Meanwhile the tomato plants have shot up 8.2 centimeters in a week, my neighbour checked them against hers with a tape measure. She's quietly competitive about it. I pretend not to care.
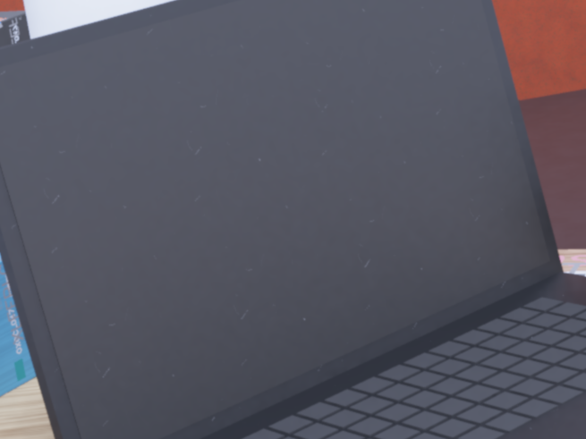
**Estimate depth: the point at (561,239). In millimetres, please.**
3555

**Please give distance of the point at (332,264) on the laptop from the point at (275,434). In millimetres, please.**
111

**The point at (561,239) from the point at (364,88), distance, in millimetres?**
2600

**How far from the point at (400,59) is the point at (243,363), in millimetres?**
199

